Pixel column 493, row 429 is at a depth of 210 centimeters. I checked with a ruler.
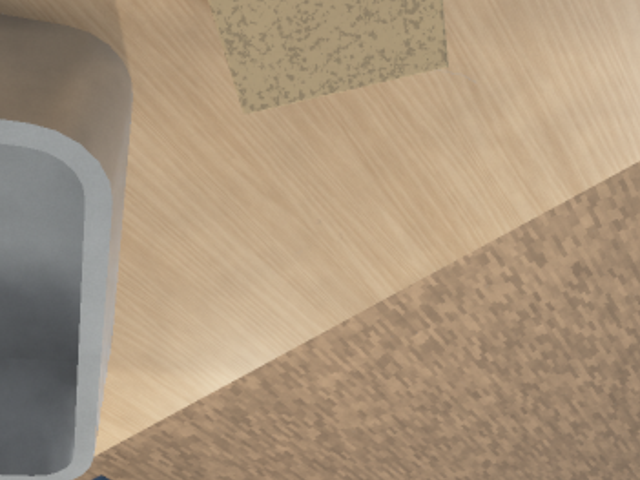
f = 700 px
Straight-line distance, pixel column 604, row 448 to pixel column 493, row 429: 41.6 centimeters.
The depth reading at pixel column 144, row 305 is 33.2 centimeters.
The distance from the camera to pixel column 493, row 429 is 210 centimeters.
